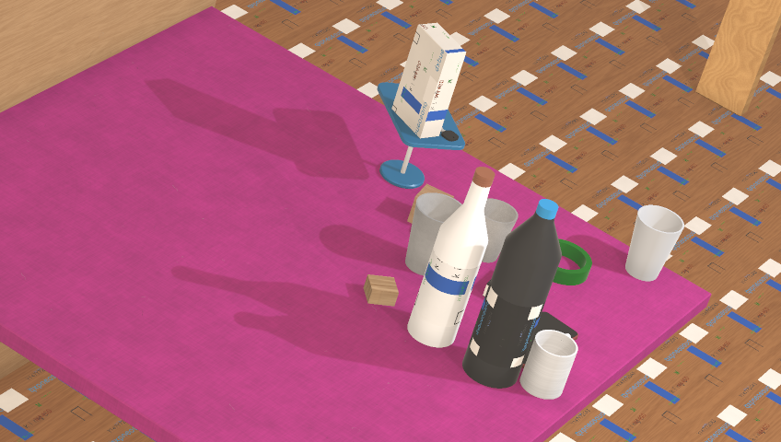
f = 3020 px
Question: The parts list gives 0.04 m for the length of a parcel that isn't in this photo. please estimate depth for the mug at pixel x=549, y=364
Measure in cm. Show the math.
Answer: Physical span ≈ 10.5 cm
Opposite edges: (537, 396), (560, 332)
Span in pixels = √((560 - 537)² + (396 - 332)²) = 68 px
Depth = focal length × physical span / span in pixels = 3020 × 10.5 / 68 = 466.3 cm
